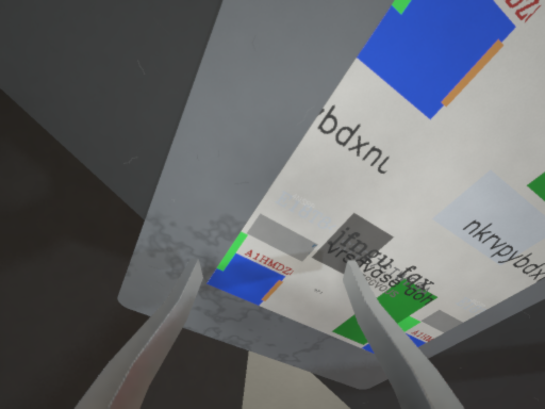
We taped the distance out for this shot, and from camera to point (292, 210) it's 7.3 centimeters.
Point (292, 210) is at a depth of 7.3 centimeters.
